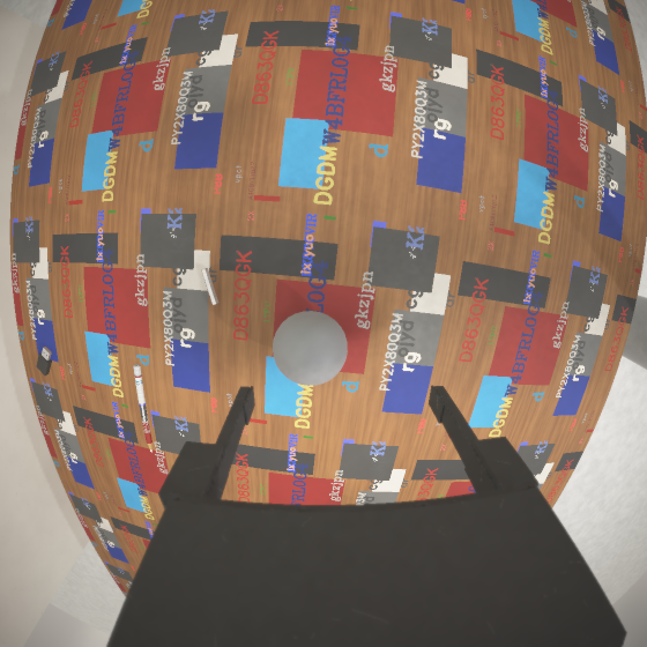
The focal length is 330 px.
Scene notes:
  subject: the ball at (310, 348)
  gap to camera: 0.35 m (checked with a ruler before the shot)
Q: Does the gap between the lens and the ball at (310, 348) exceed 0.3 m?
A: Yes
